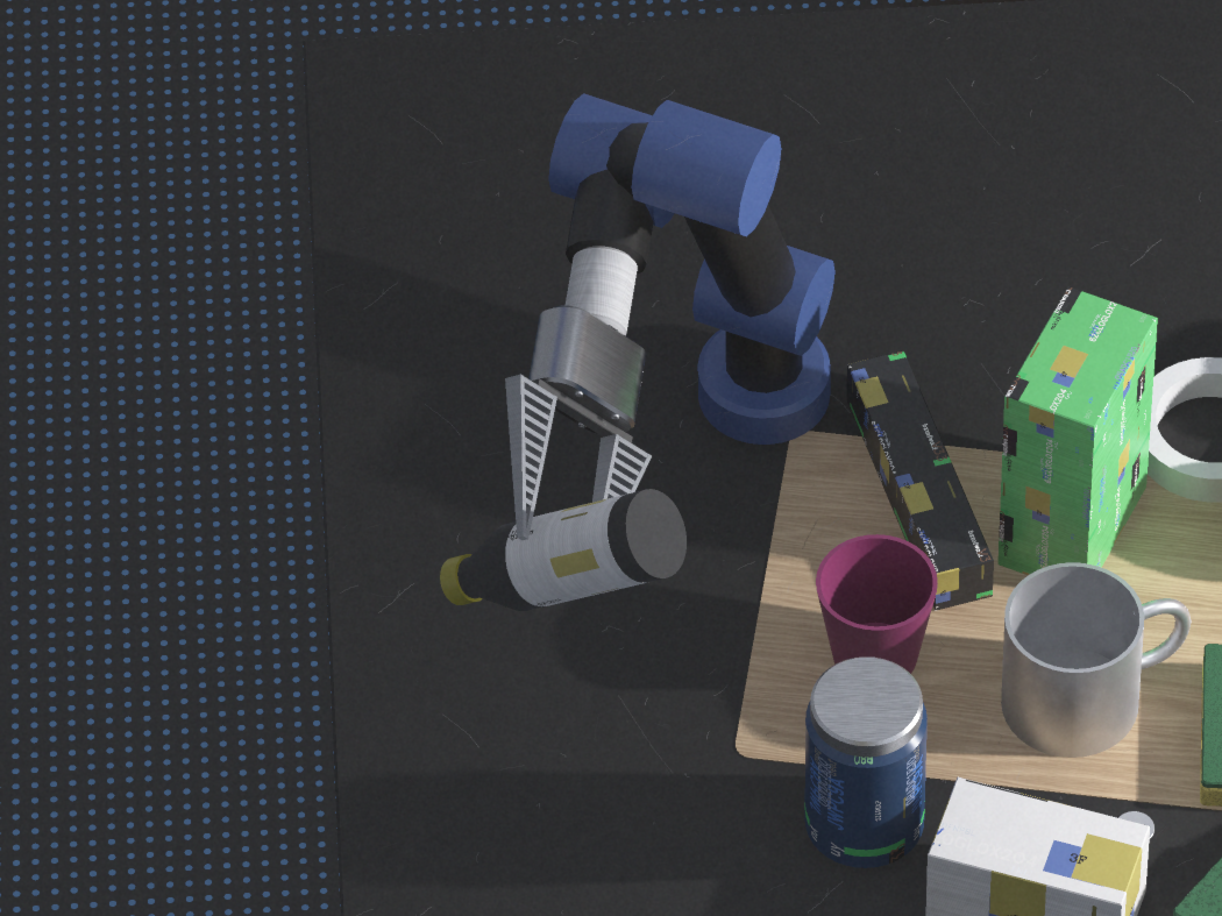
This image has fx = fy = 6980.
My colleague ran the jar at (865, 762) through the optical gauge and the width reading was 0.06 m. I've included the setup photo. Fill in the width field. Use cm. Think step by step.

Actual span = 6.0 cm (as stated)
No estimate is needed, so the answer is 6.0 cm.
